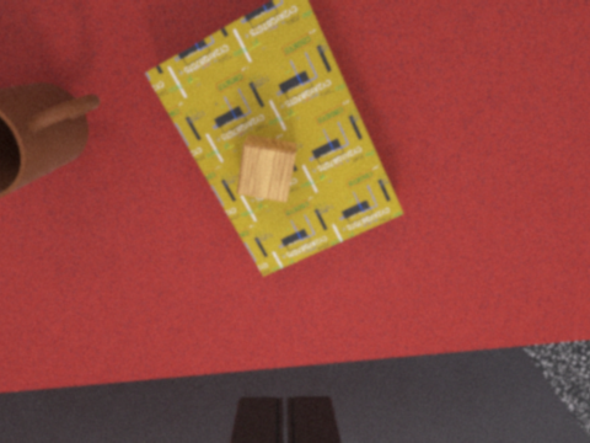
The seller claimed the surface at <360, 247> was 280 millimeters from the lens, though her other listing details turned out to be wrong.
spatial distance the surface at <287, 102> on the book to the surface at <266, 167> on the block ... 57 millimeters
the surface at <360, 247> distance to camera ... 434 millimeters
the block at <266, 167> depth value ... 333 millimeters
